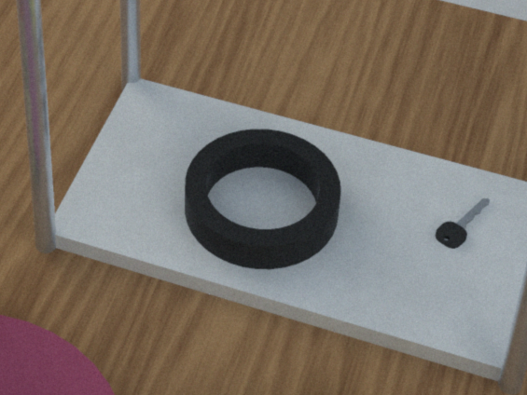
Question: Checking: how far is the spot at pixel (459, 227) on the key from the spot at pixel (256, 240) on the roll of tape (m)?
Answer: Approximately 0.14 metres.

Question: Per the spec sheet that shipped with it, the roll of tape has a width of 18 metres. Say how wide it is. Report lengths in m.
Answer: I think there's been a mix-up: it looks like 0.1 metres, not 18 metres.

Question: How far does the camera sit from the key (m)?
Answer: Close to 1.11 metres.

